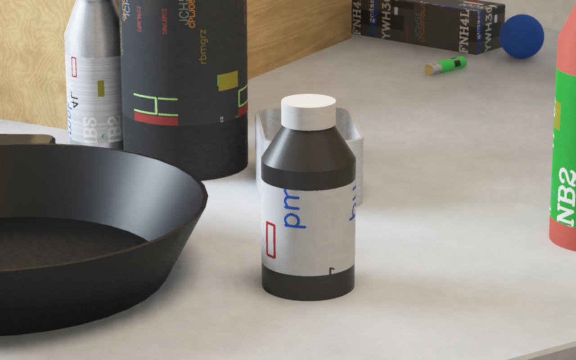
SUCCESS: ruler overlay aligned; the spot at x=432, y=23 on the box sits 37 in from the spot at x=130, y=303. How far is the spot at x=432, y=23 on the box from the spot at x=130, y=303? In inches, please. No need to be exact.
It comes to 37 in.
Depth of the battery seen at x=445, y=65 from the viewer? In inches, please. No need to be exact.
Depth: 77 in.
